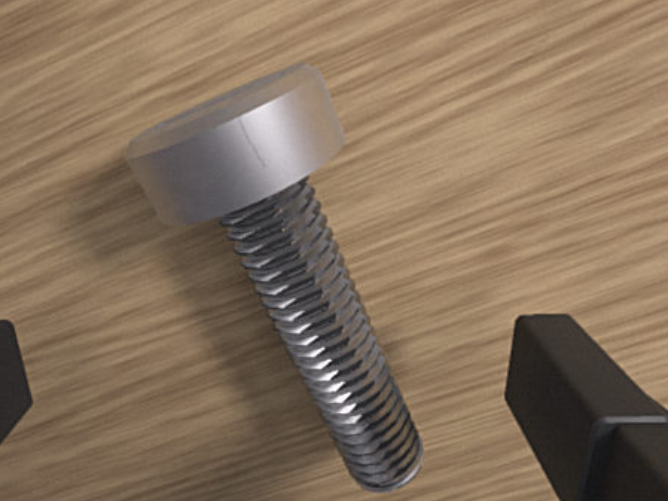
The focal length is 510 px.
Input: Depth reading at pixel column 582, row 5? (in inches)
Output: approx. 4.1 inches
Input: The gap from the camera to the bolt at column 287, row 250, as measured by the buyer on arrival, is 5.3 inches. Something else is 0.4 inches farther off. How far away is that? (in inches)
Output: 5.7 inches
